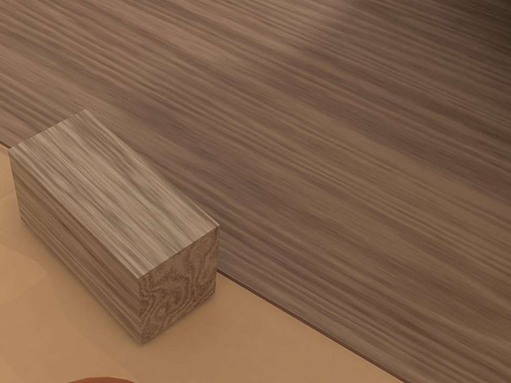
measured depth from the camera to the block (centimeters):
27
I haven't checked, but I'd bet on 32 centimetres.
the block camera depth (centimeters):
27
